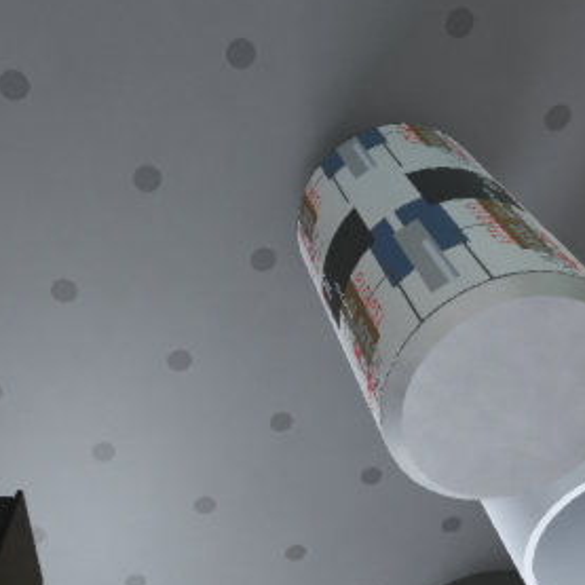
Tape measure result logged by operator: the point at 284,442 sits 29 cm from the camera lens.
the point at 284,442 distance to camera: 29 cm
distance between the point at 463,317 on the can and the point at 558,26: 11 cm
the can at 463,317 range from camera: 17 cm
